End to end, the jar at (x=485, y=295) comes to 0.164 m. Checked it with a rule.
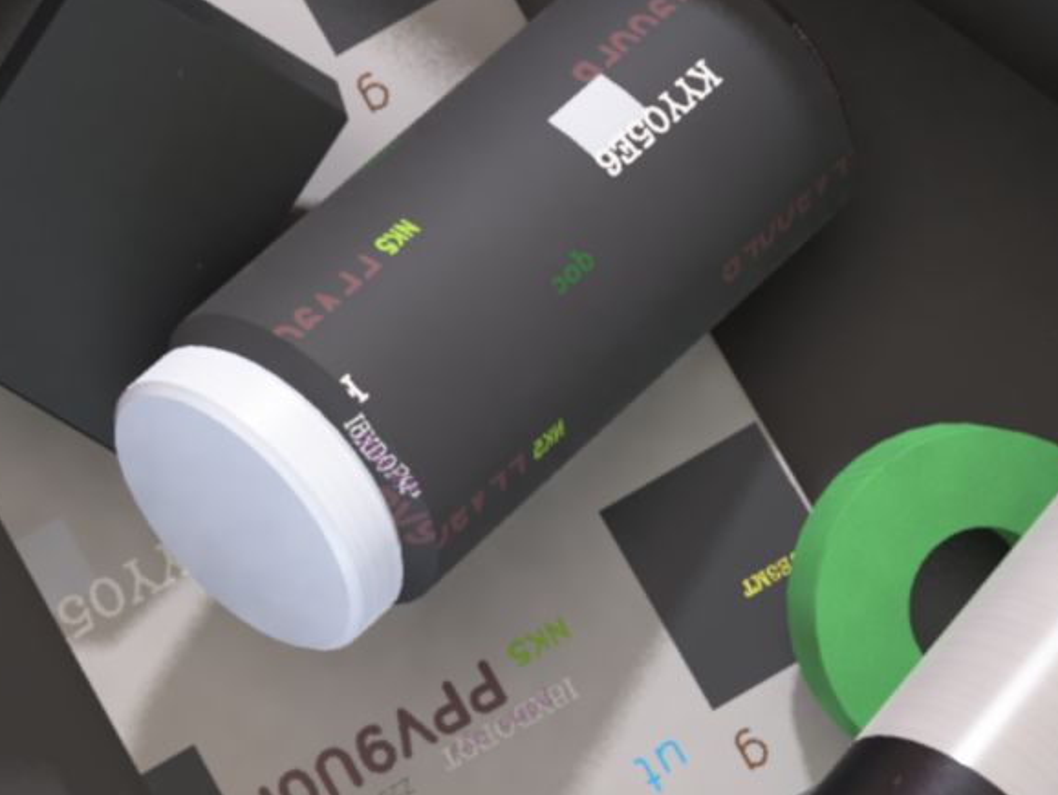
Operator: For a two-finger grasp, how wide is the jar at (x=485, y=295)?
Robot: 0.07 m
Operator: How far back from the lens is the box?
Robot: 1.164 m
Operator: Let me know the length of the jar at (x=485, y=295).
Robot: 0.164 m
